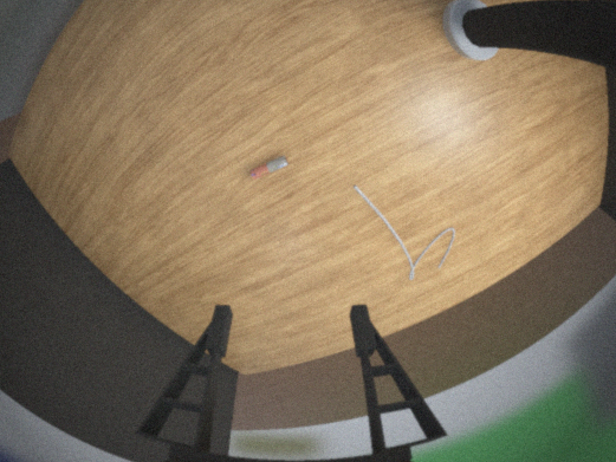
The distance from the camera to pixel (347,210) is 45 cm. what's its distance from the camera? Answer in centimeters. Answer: 45 cm
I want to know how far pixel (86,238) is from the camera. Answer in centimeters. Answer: 46.5 cm
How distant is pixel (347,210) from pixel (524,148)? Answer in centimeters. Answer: 41.1 cm
